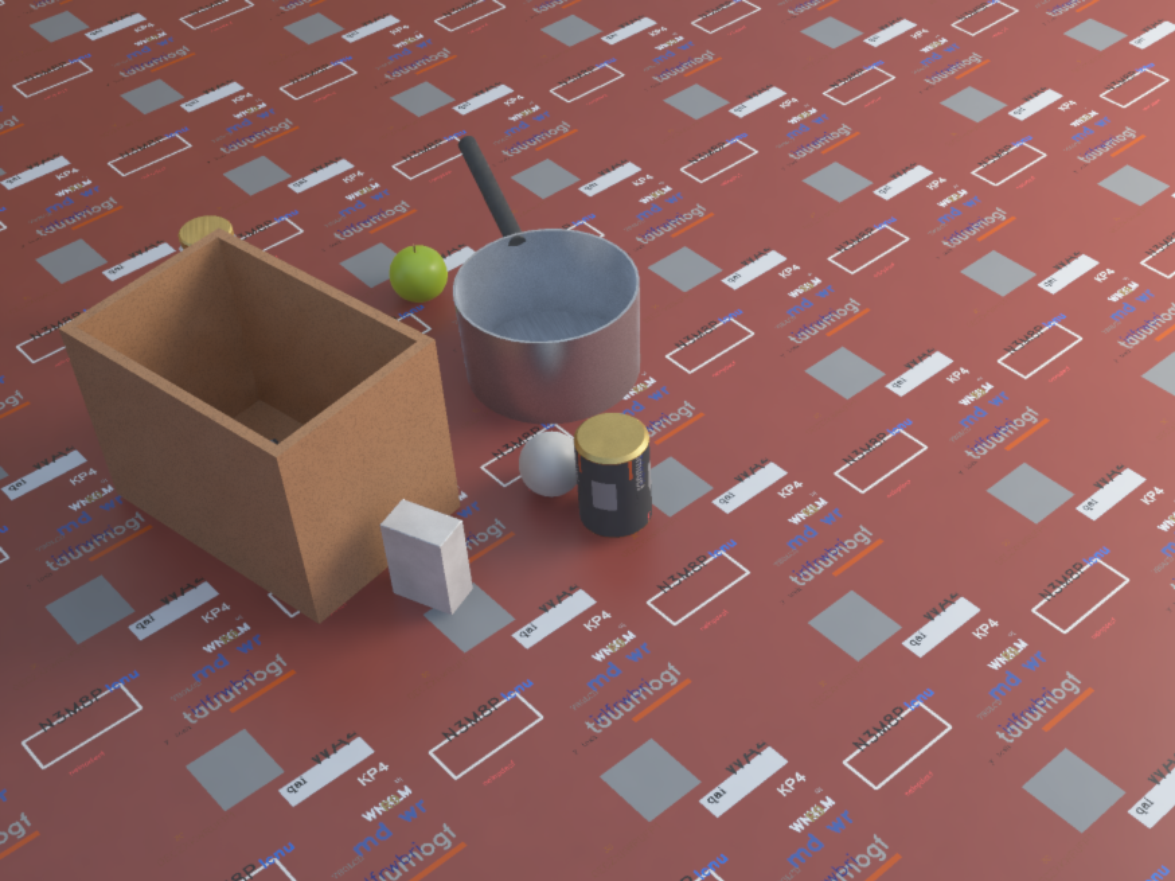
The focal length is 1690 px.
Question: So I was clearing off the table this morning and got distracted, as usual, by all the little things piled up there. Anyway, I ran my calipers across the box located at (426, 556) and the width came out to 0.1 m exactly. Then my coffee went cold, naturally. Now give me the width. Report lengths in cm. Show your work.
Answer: Real size ≈ 10.0 cm, as given
There's nothing to calculate: the width is 10.0 cm.
